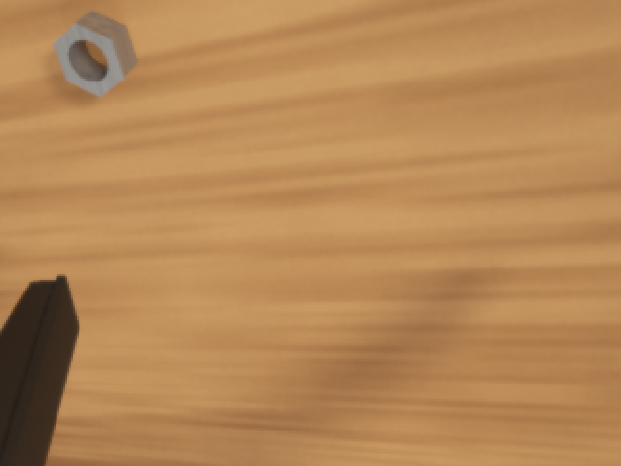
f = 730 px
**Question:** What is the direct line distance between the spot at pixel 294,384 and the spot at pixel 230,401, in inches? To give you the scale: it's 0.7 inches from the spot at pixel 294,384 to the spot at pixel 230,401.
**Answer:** 0.7

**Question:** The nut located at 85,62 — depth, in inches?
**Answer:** 4.3

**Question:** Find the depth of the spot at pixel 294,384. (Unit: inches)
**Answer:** 5.8

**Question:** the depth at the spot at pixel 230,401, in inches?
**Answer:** 6.1

